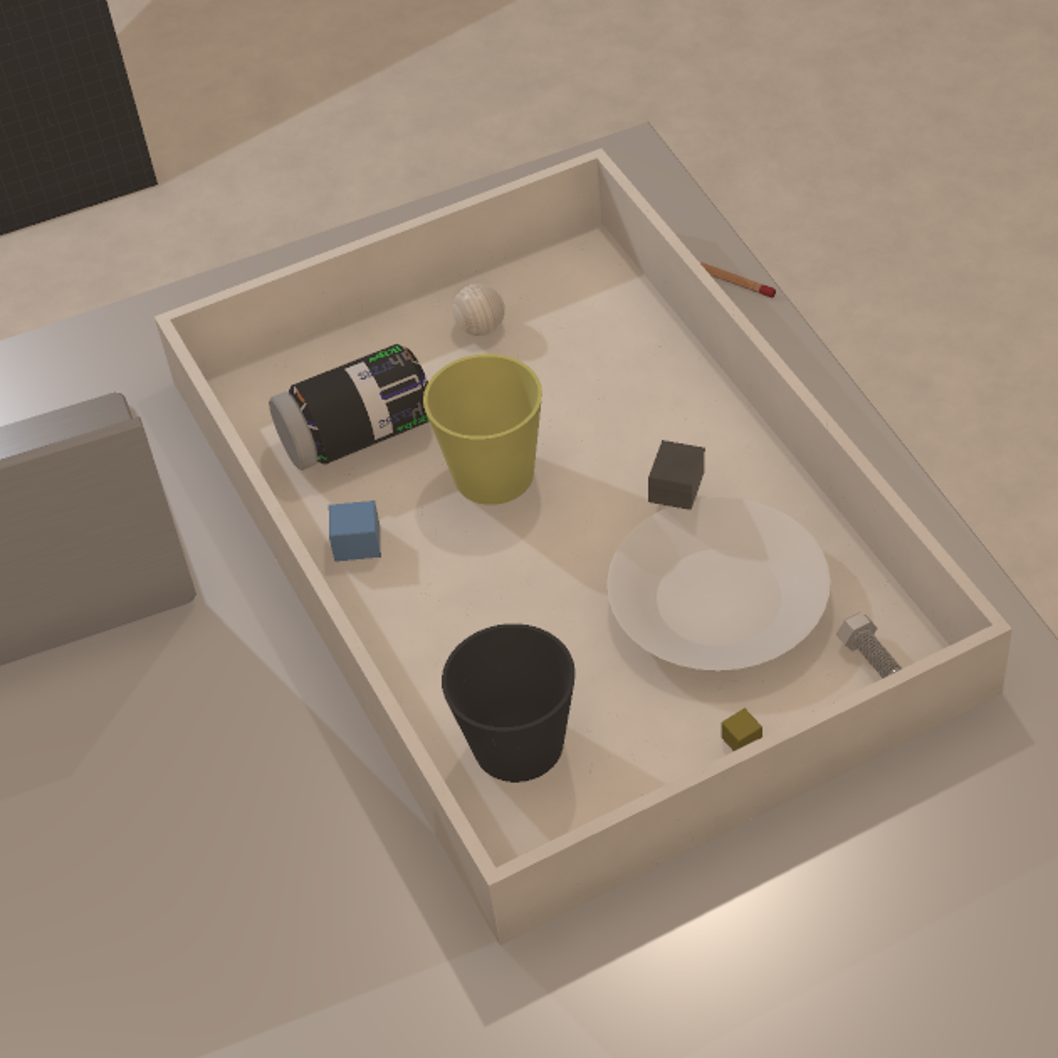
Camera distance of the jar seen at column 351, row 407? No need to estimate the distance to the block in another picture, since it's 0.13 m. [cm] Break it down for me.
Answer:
Actual size ≈ 6.3 cm
Edge pixels: (337, 368), (368, 445)
Apparent size = √((368 - 337)² + (445 - 368)²) = 83 px
Focal length ≈ 2110 px
Depth = focal length × actual size / apparent size = 2110 × 6.3 / 83 = 160.2 cm
